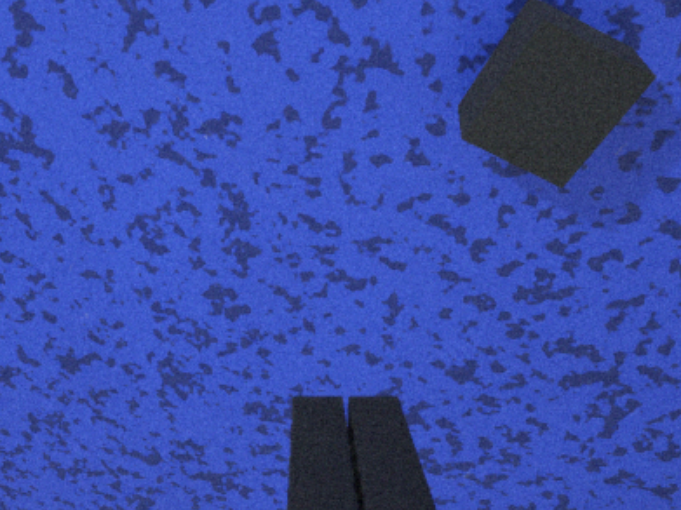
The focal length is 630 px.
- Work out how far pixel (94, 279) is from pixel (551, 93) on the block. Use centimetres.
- 21.5 cm
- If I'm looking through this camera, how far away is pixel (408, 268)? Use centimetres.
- 26.9 cm
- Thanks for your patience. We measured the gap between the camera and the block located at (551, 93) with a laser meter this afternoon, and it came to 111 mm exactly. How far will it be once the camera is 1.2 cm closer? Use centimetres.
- 9.9 cm
